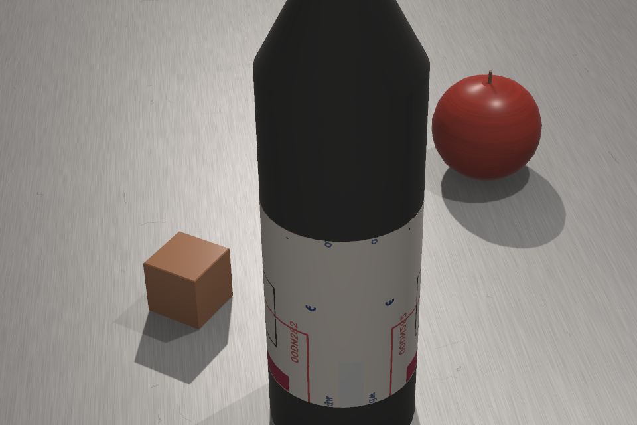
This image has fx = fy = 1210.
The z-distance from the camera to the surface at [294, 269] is 0.629 metres.
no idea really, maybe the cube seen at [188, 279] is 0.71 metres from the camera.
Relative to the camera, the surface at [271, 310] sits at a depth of 0.666 metres.
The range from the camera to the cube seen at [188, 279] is 0.77 metres.
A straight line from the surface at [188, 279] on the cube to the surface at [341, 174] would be 0.216 metres long.
